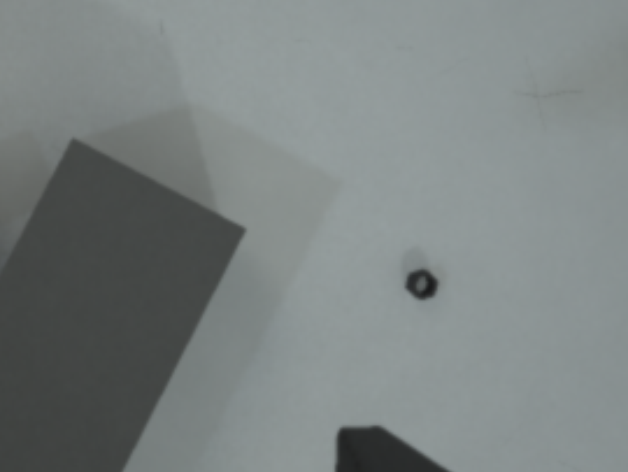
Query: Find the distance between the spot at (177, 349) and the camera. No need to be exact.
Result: The z-distance from the camera to the spot at (177, 349) is 21cm.
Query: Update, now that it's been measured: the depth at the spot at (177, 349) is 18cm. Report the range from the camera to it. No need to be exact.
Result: The range from the camera to the spot at (177, 349) is 18cm.
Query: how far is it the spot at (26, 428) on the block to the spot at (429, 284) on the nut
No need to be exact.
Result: The vector from the spot at (26, 428) on the block to the spot at (429, 284) on the nut has a length of 13cm.
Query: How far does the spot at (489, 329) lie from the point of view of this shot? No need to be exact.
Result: The depth of the spot at (489, 329) is 25cm.
